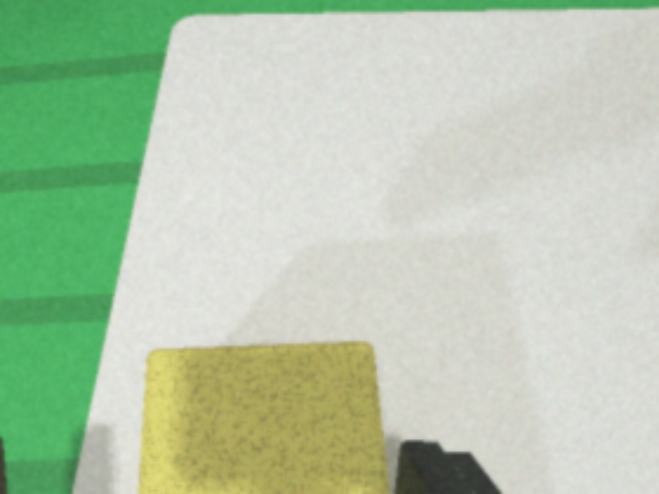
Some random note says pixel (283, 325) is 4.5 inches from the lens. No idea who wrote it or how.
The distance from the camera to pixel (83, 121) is 10.2 inches.
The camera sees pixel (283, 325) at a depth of 8.3 inches.
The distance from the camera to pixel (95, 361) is 8 inches.
